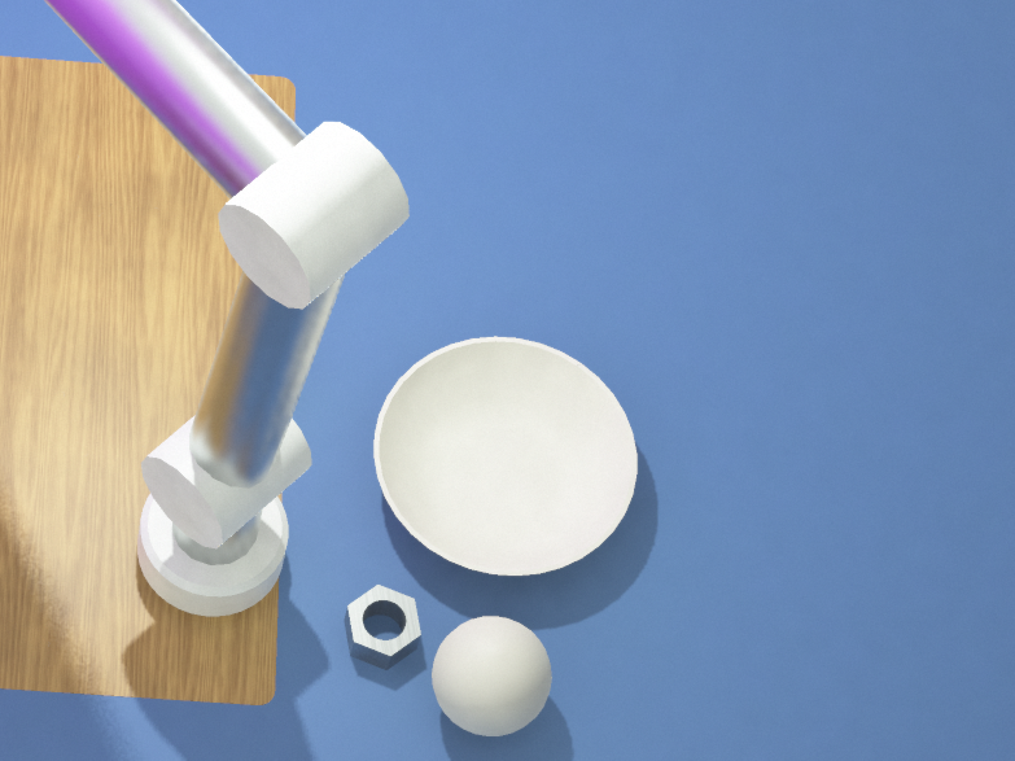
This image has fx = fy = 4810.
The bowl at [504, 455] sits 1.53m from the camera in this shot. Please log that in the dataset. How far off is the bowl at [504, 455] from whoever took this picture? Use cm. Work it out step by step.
Distance from the camera = 153.0 cm (given)
So the depth is 153.0 cm.
